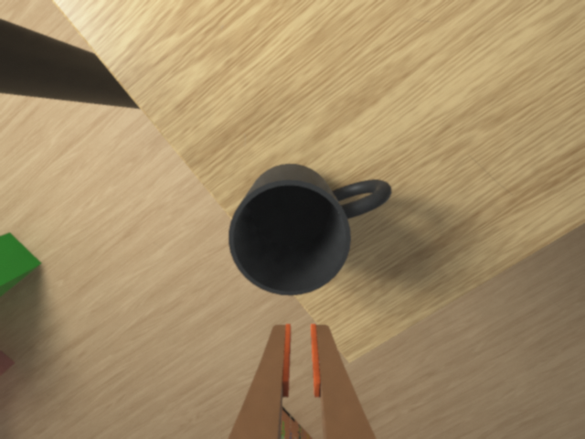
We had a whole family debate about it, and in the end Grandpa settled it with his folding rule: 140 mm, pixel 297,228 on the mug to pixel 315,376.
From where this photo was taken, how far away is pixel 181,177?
Roughly 801 mm.
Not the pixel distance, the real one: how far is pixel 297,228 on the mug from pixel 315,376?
140 mm.
